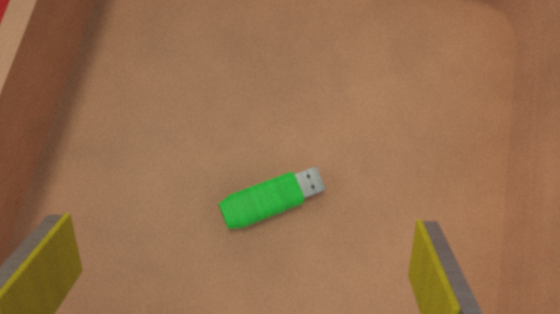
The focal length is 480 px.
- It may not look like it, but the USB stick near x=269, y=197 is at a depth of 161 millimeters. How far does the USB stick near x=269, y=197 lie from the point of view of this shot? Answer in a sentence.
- You said it's 161 millimeters.
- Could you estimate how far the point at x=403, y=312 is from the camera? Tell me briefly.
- Depth: 167 millimeters.
